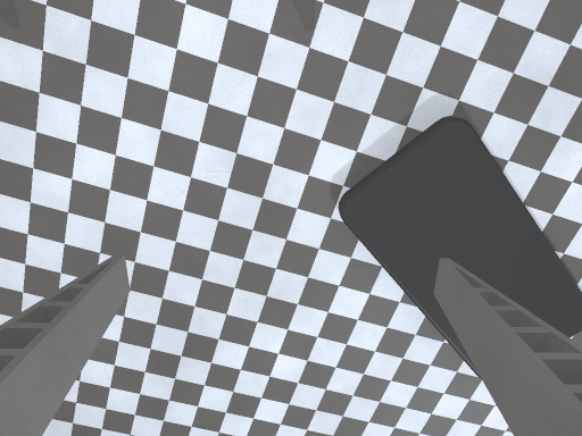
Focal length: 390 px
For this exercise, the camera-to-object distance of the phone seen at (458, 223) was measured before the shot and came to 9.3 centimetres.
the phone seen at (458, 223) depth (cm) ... 9.3
